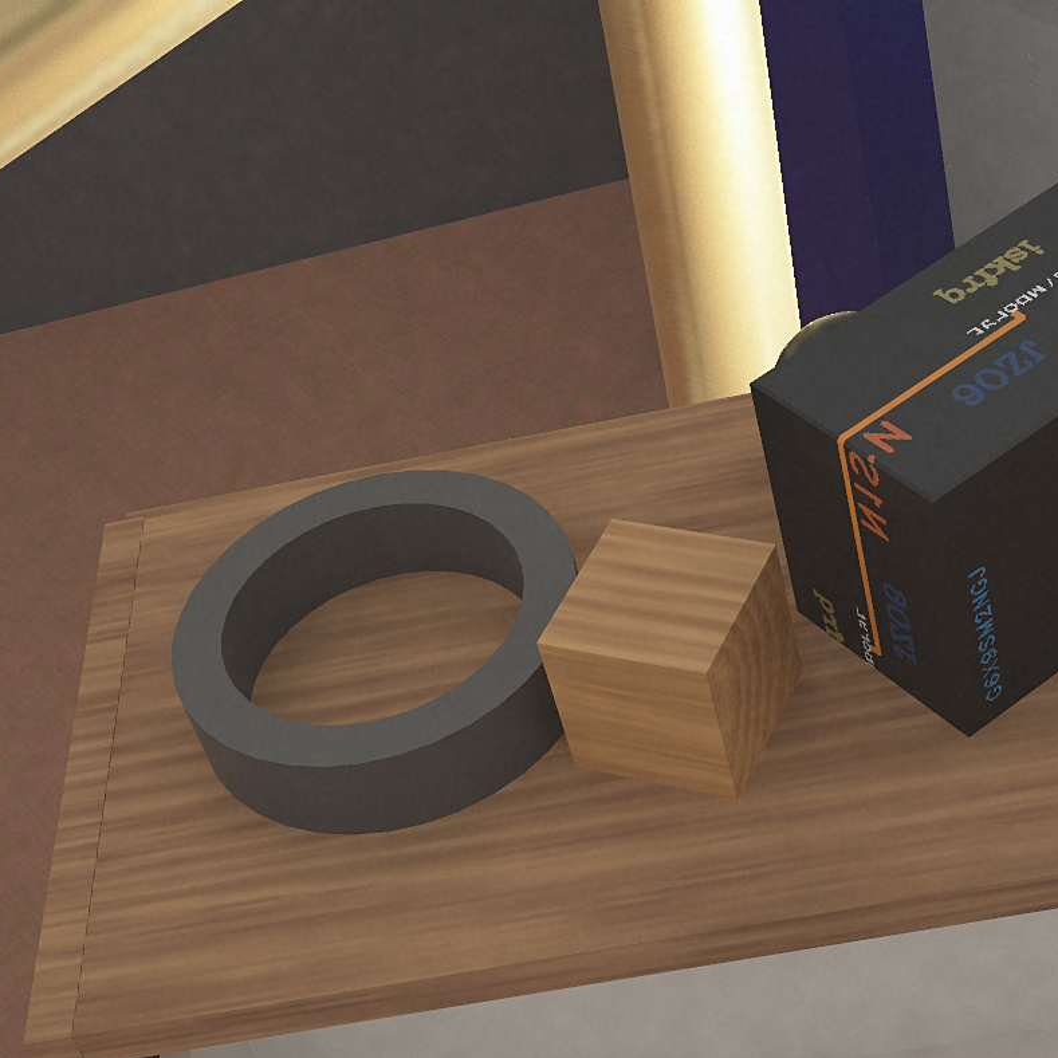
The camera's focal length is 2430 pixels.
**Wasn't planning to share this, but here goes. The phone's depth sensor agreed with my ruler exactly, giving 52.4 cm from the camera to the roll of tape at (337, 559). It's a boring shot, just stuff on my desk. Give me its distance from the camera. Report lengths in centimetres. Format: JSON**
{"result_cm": 52.4}

